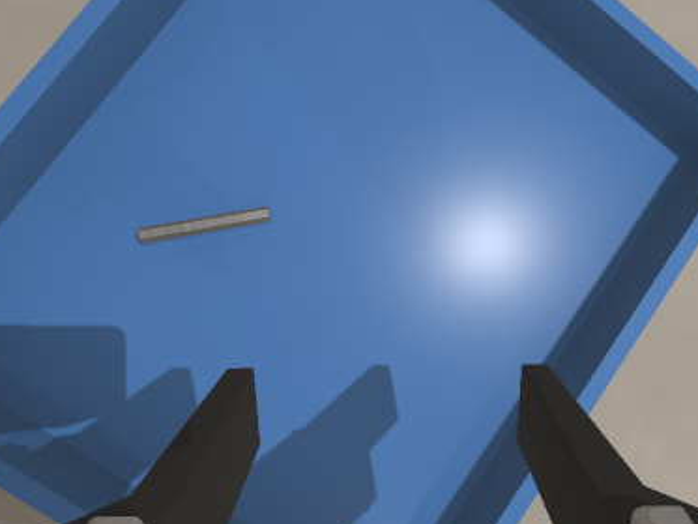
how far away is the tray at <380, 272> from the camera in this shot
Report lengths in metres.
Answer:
That's 0.18m.
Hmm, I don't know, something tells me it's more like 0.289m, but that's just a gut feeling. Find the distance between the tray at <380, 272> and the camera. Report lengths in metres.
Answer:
Roughly 0.18m.
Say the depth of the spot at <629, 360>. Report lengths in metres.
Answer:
I'd say 0.187m.
